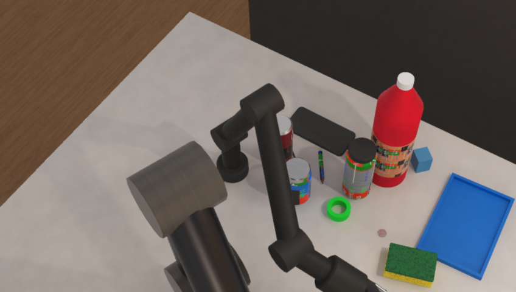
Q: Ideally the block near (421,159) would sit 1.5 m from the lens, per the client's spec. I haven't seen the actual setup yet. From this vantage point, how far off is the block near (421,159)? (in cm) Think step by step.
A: Actual size ≈ 4.8 cm
Opposite edges: (410, 162), (431, 157)
Size in the image = √((431 - 410)² + (162 - 157)²) = 22 px
Focal length ≈ 710 px
Distance = focal length · actual size / size in the image = 710 · 4.8 / 22 = 154.9 cm
